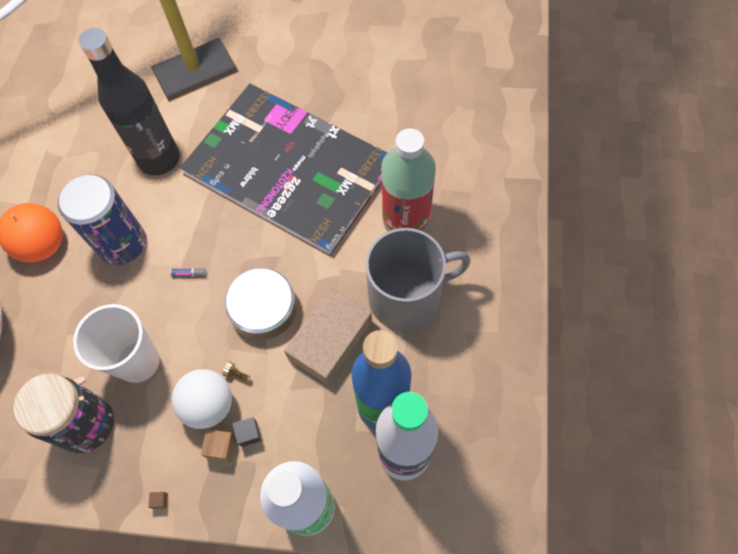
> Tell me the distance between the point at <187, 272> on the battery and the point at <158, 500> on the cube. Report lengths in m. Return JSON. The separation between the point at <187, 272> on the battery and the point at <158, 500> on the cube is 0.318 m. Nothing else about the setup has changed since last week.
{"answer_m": 0.318}
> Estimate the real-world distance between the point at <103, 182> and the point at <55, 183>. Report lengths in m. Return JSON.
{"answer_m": 0.217}
